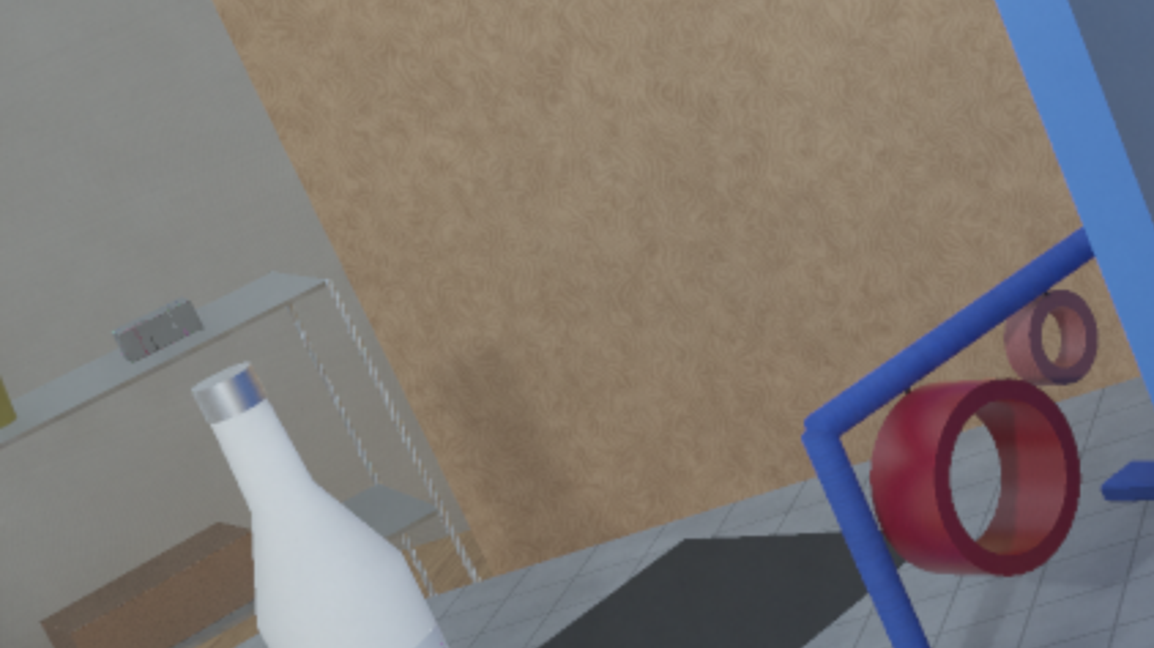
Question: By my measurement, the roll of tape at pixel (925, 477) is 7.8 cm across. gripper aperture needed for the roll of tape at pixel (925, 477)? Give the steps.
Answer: Real size = 7.8 cm (given)
There's nothing to calculate: the width is 7.8 cm.
